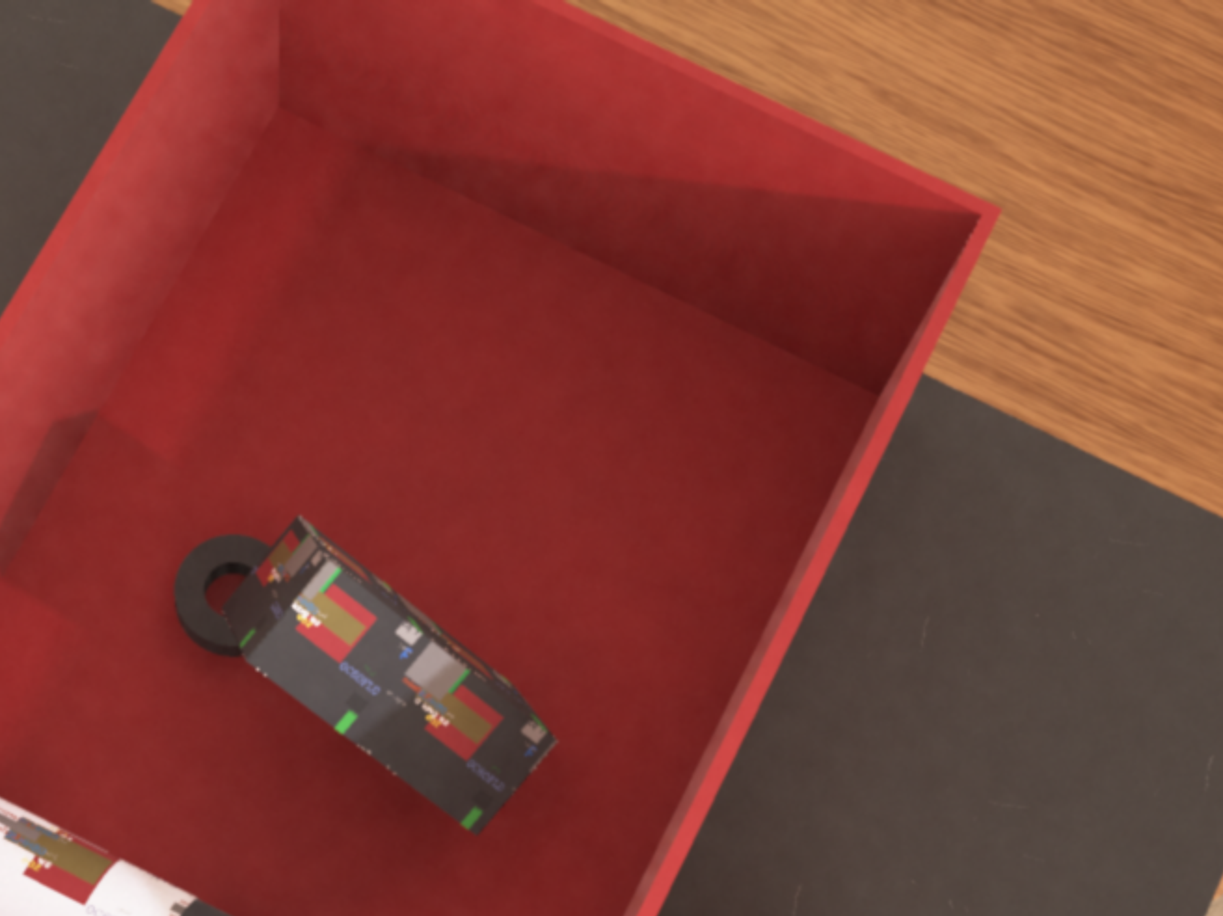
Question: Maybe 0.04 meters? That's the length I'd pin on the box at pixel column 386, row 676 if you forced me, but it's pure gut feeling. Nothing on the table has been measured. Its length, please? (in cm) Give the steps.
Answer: Distance ≈ 132.9 cm
Opposite edges: (252, 571), (520, 784)
Apparent size = √((520 − 252)² + (784 − 571)²) = 342 px
Focal length ≈ 2630 px
True size = distance × apparent size ÷ focal length = 132.9 × 342 ÷ 2630 = 17.3 cm
